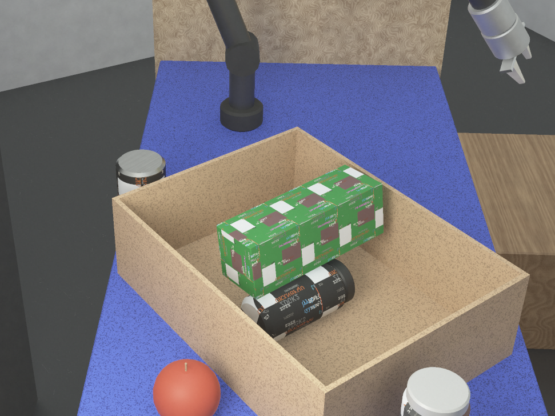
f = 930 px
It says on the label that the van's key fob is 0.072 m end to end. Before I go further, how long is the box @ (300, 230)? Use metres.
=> 0.219 m
